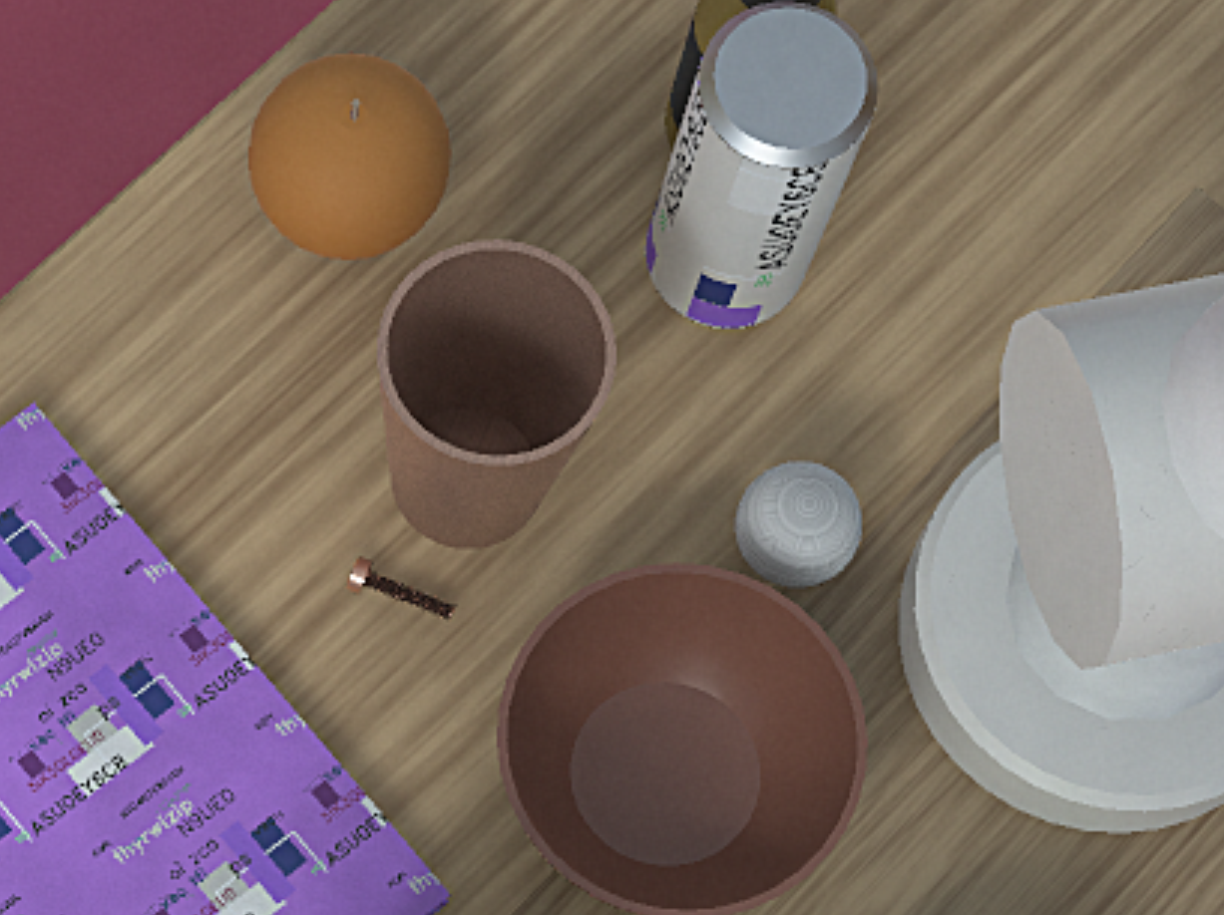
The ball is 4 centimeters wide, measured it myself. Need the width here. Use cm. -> 4 centimeters
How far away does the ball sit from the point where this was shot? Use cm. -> About 126 centimeters
